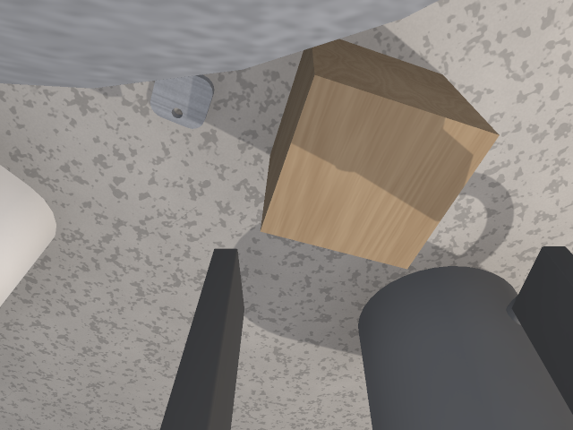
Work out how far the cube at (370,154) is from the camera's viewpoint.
Approximately 0.103 metres

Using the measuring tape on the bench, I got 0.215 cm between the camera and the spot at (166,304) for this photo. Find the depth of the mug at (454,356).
Approximately 0.155 metres

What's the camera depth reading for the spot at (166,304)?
I think there's been a mix-up: it looks like 0.215 metres, not 0.215 cm.

